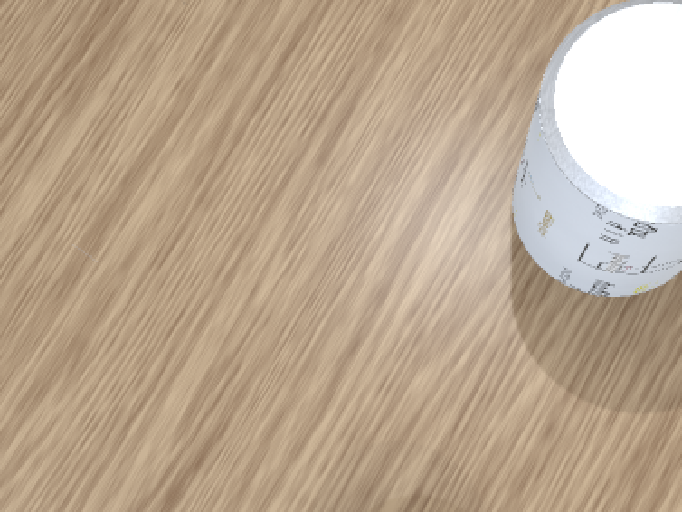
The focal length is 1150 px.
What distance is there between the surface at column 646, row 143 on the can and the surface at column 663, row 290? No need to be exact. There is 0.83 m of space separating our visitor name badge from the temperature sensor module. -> Around 0.11 m.
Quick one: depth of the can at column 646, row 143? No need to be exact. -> 0.35 m, roughly.
